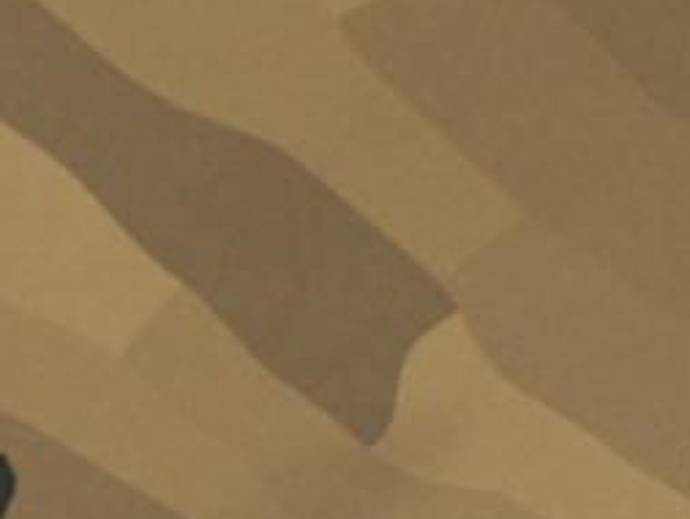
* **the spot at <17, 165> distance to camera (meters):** 0.13
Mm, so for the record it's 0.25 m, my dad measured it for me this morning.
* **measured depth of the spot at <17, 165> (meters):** 0.25
